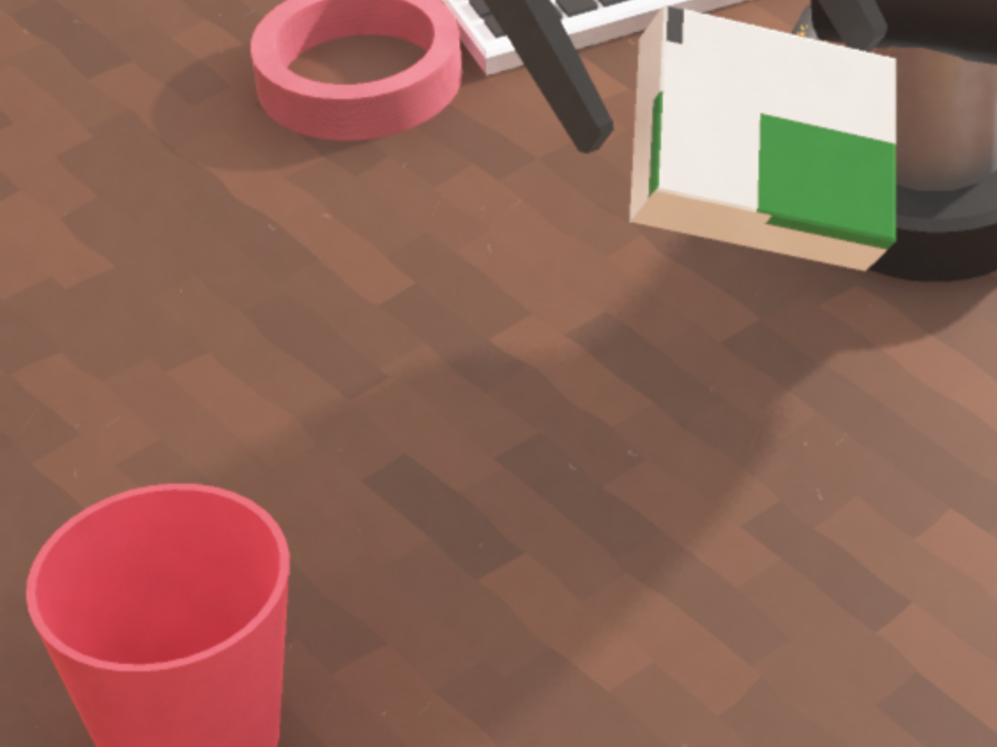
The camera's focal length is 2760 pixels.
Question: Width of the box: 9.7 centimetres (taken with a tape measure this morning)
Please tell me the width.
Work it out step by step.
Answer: Real span: about 9.7 cm (from the question)
No estimate is needed, so the answer is 9.7 cm.
